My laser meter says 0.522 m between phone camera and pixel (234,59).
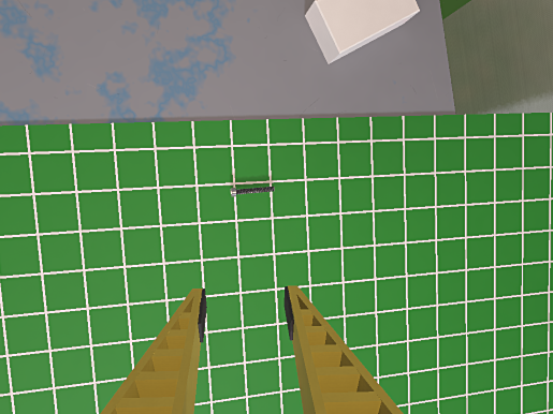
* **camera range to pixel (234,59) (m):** 0.522
